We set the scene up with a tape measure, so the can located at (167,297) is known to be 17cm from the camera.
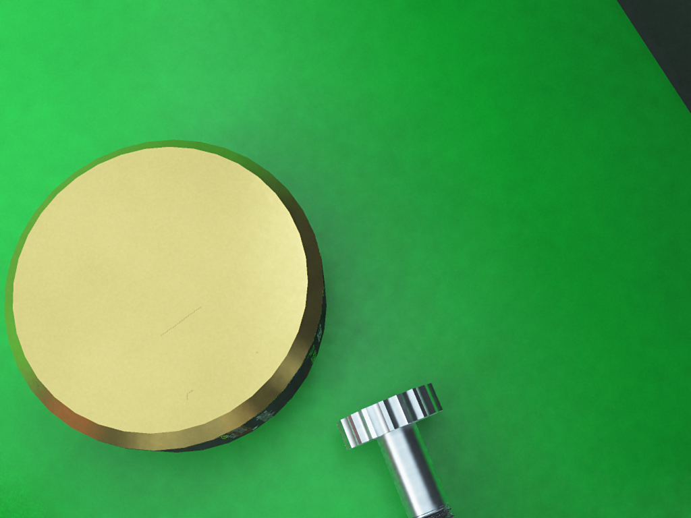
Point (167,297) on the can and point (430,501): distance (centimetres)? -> 7.7cm
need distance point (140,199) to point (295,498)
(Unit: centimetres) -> 8.4cm
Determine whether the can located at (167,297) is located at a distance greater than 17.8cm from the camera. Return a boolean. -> False
